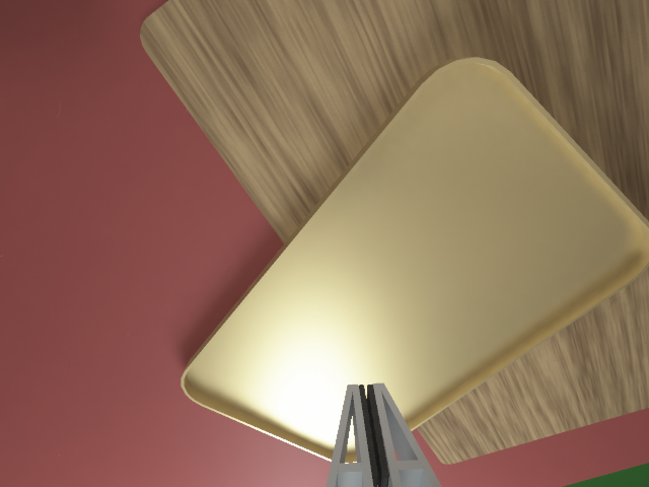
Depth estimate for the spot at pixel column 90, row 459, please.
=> 34.9cm
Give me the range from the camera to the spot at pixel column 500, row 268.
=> 23.1cm
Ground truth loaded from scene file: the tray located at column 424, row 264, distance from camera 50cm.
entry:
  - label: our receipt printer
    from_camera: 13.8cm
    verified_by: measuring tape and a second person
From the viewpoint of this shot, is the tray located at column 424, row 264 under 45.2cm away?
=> no
